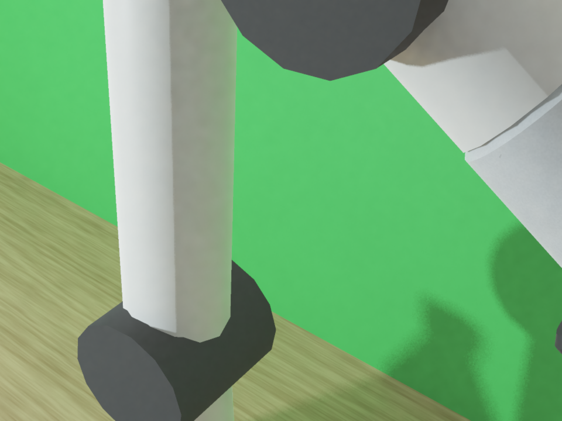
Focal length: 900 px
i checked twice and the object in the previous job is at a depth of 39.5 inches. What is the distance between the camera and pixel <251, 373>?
Around 30.2 inches.
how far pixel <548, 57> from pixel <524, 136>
Around 0.9 inches.
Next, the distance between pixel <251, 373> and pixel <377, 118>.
Around 10 inches.
